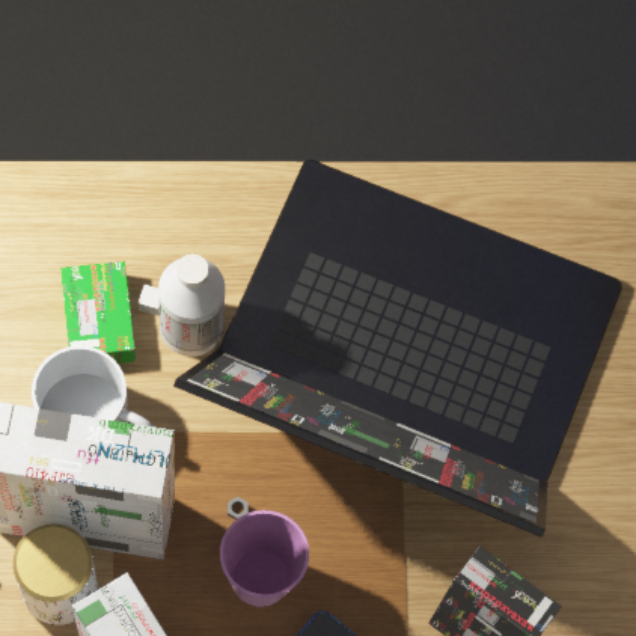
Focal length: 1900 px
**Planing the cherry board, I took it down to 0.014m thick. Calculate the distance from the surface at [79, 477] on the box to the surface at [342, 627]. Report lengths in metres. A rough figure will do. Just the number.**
0.3

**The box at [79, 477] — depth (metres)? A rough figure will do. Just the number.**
1.6

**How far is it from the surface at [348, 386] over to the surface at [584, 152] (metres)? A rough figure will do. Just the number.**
1.1

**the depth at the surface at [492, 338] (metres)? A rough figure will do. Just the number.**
1.9

